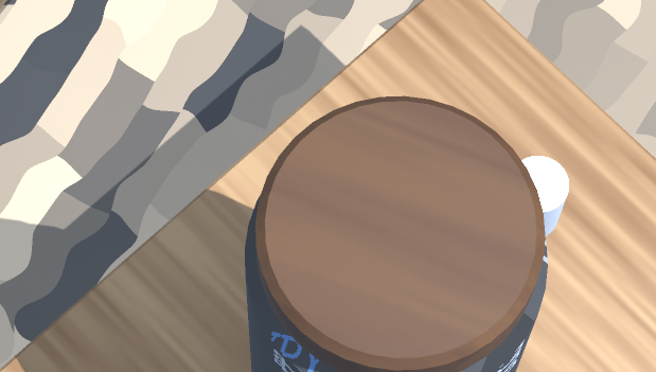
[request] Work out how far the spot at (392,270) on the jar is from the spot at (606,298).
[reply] From the spot at (392,270) on the jar to the spot at (606,298) it is 0.158 m.
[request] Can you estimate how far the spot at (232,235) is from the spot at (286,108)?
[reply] The spot at (286,108) and the spot at (232,235) are 0.139 m apart.
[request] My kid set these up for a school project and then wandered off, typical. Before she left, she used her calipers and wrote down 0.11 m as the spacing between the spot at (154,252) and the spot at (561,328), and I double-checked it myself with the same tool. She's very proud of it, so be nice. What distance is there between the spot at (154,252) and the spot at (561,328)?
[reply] From the spot at (154,252) to the spot at (561,328) it is 0.11 m.
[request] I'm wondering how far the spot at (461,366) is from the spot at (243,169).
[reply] The spot at (243,169) and the spot at (461,366) are 0.161 m apart.
